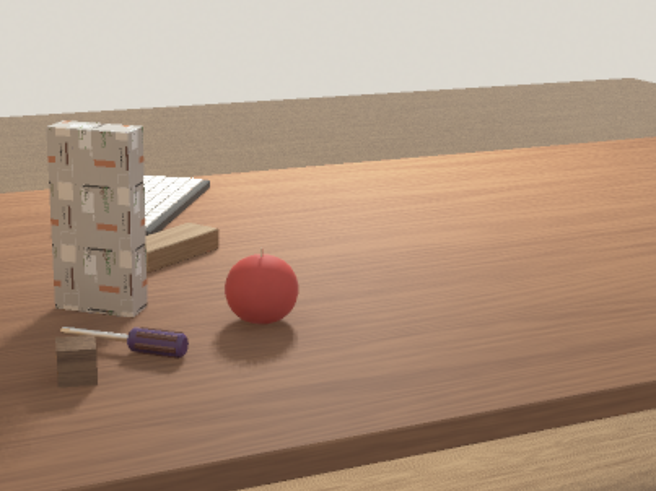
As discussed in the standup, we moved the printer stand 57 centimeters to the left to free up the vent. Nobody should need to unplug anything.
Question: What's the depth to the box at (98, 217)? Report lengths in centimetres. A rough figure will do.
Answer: 130

